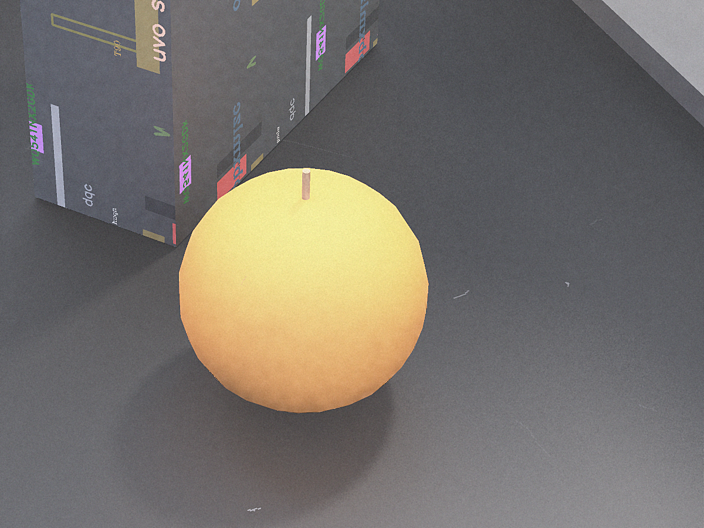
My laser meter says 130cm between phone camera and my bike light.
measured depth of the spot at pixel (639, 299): 71.6cm
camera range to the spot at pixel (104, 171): 72.5cm
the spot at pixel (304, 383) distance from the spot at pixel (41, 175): 16.7cm
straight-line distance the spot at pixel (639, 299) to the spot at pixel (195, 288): 17.2cm
